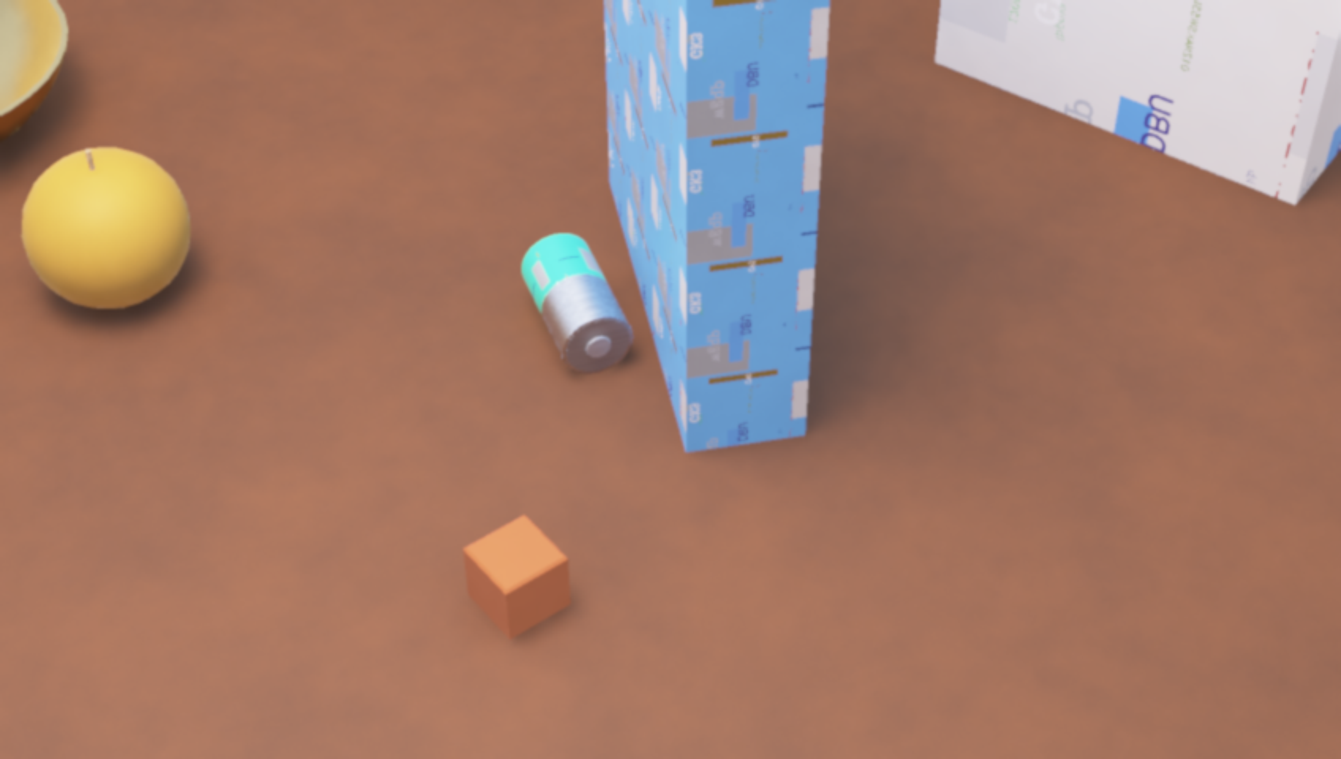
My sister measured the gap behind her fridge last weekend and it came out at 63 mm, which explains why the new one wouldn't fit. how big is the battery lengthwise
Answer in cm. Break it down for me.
Distance ≈ 94.5 cm
Edge pixels: (544, 238), (608, 367)
Apparent span = √((608 − 544)² + (367 − 238)²) = 144 px
Focal length ≈ 2100 px
Physical span = distance × apparent span ÷ focal length = 94.5 × 144 ÷ 2100 = 6.5 cm
